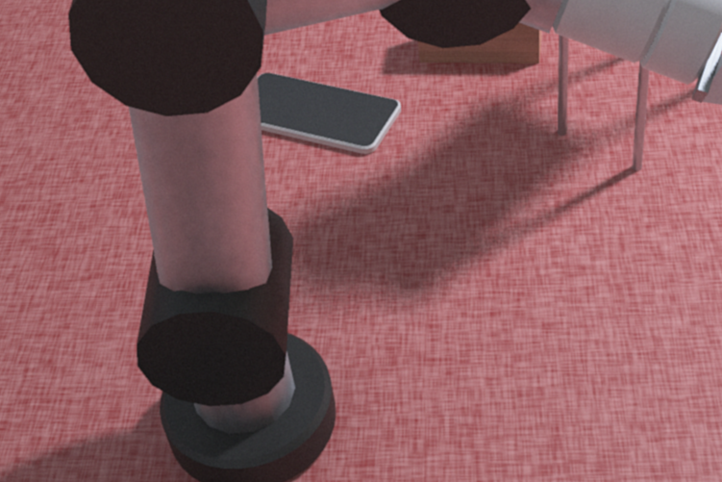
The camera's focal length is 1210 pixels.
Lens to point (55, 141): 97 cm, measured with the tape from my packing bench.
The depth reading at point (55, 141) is 97 cm.
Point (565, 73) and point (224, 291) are 35.9 cm apart.
